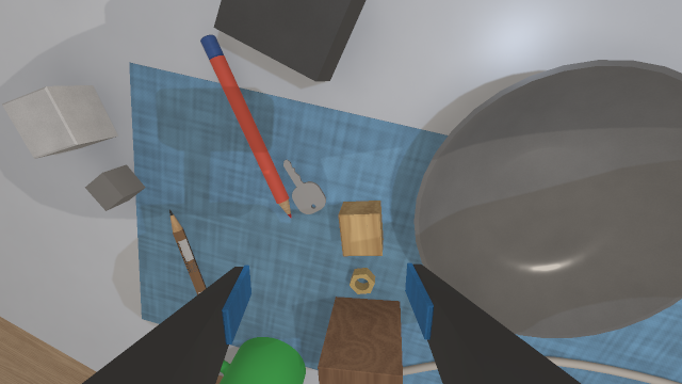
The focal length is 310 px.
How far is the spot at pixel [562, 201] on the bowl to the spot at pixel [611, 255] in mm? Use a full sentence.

The direct distance between the spot at pixel [562, 201] on the bowl and the spot at pixel [611, 255] works out to 54 millimeters.

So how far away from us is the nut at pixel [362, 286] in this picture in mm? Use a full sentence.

The scene depth at the nut at pixel [362, 286] is 271 millimeters.

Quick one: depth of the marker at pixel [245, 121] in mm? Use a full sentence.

The marker at pixel [245, 121] is at a depth of 230 millimeters.

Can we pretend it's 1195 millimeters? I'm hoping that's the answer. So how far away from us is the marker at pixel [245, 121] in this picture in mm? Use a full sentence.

The camera is separated from the marker at pixel [245, 121] by 230 millimeters.

